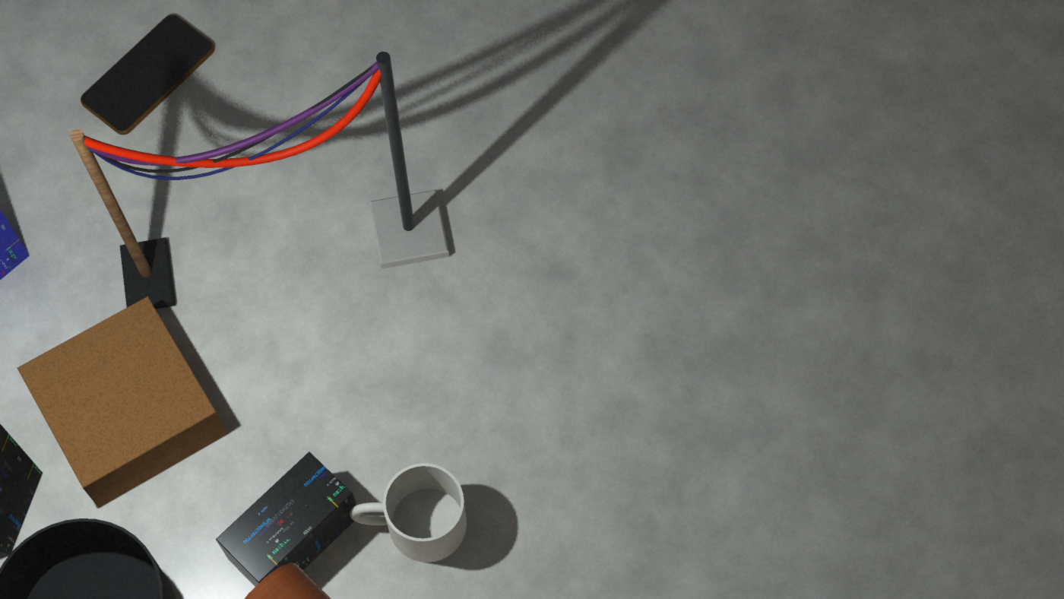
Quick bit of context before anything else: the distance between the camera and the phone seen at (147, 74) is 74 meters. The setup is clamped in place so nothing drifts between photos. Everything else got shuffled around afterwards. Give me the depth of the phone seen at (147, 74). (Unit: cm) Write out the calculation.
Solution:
74 meters can't be right, so I'll go by the picture.
Actual size ≈ 15.7 cm
Edge pixels: (100, 119), (194, 29)
Apparent size = √((194 − 100)² + (119 − 29)²) = 130 px
Focal length ≈ 1680 px
Distance from the camera = focal length × actual size / apparent size = 1680 × 15.7 / 130 = 202.9 cm
